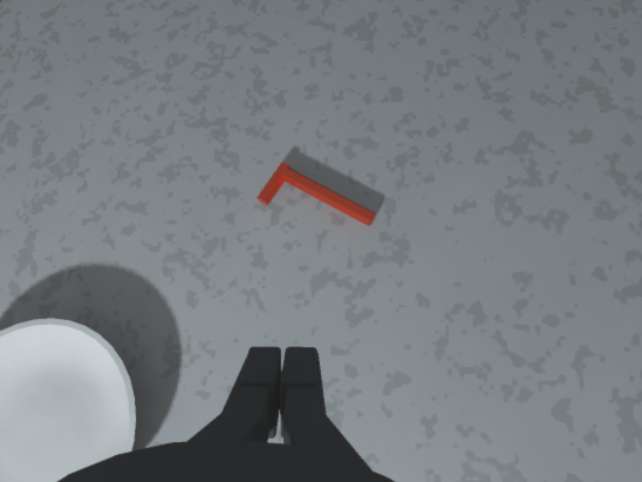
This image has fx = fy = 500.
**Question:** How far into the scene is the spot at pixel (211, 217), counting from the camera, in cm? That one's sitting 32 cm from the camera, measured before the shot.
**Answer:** Depth: 32 centimetres.

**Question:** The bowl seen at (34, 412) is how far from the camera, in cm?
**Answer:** It's 28.9 centimetres away.

